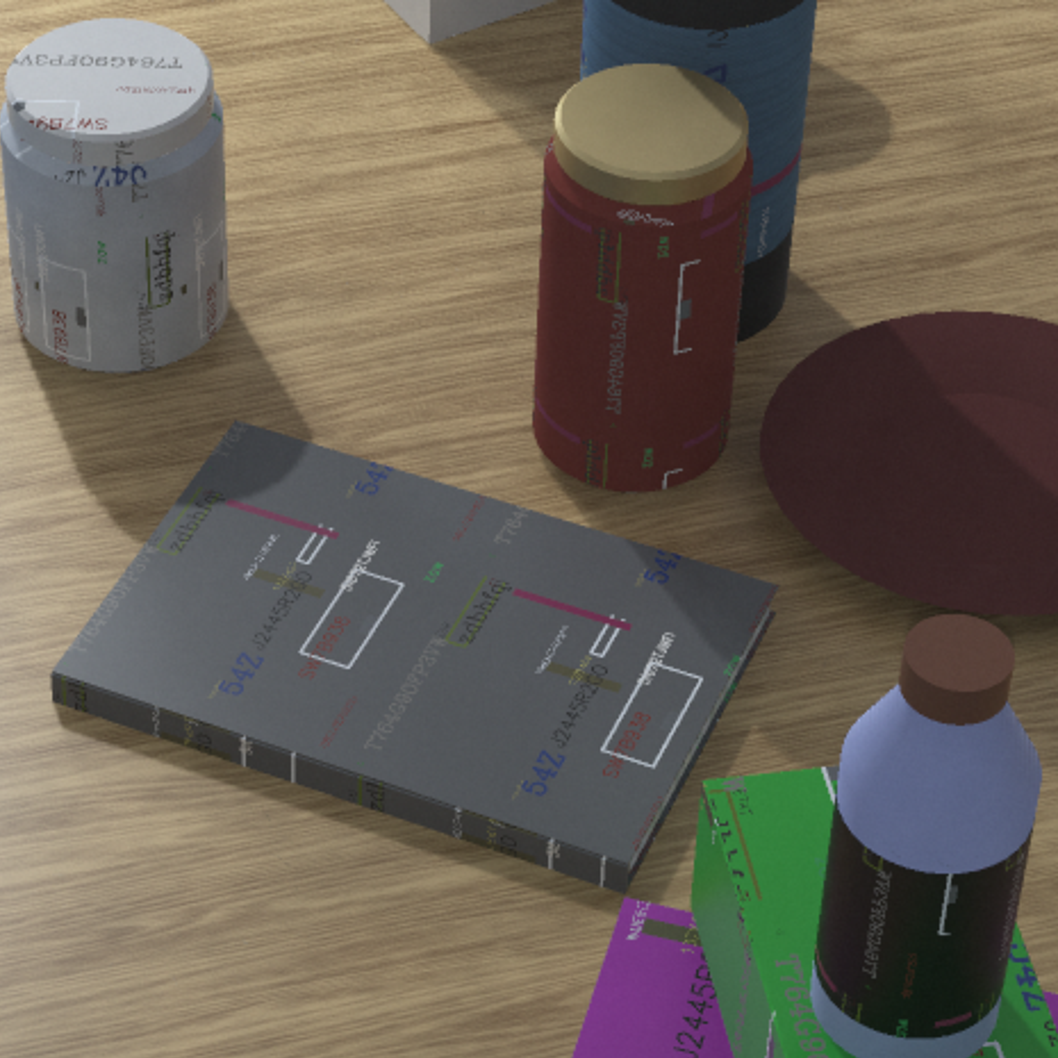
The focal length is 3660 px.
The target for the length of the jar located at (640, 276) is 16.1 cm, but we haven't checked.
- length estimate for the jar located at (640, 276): 16.3 cm
